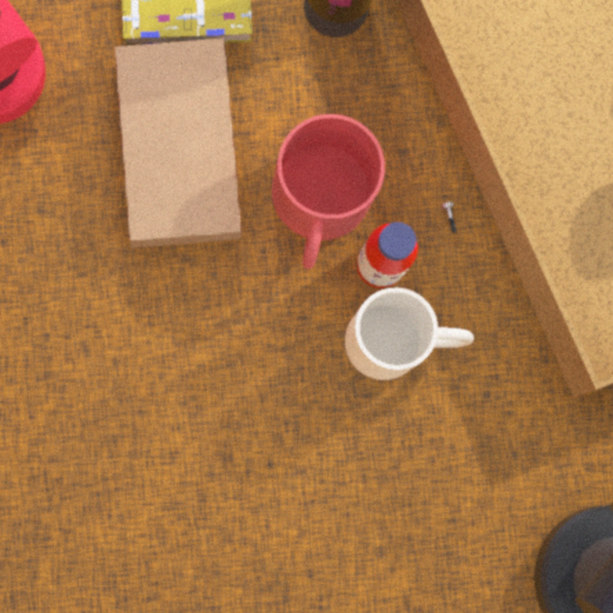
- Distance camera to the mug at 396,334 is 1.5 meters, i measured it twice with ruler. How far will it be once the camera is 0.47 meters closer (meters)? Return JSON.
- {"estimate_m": 1.03}
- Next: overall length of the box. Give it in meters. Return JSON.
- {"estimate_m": 0.2}
